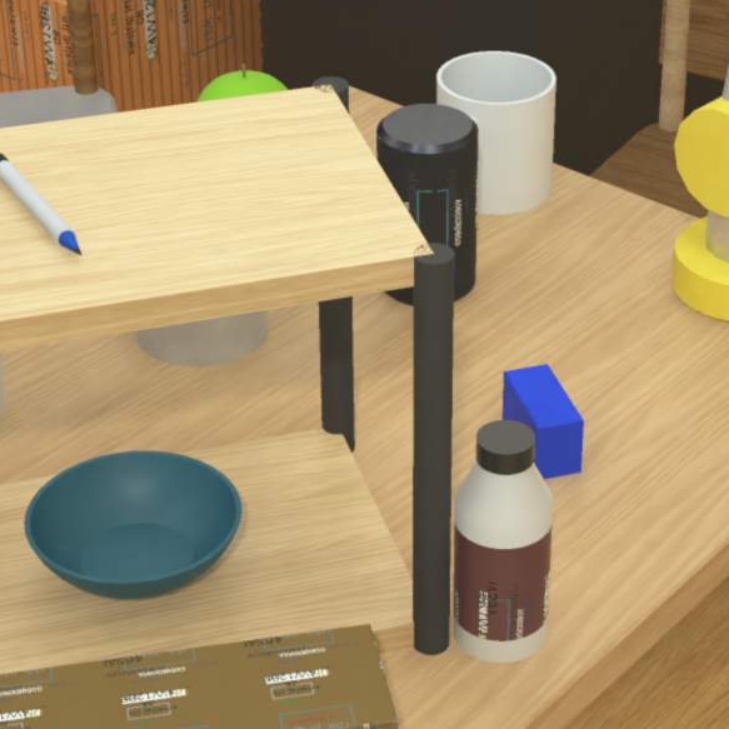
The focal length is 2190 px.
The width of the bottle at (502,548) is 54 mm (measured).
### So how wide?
54 mm

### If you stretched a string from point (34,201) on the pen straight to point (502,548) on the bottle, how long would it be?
about 317 mm

